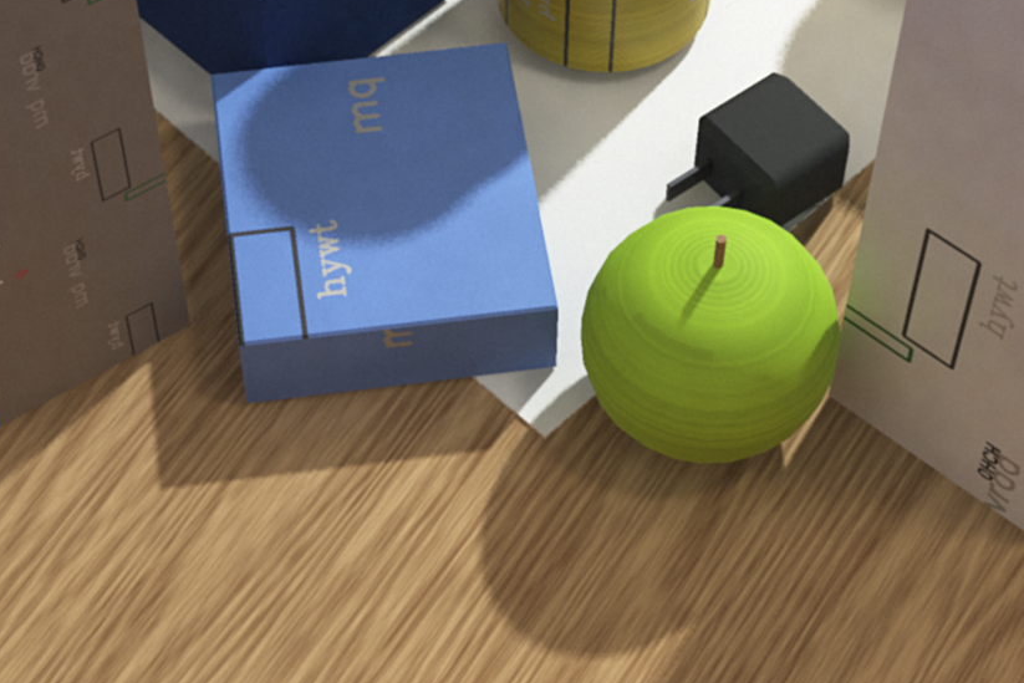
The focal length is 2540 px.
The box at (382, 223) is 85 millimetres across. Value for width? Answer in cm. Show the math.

Physical span = 8.5 cm (from the question)
There's nothing to calculate: the width is 8.5 cm.
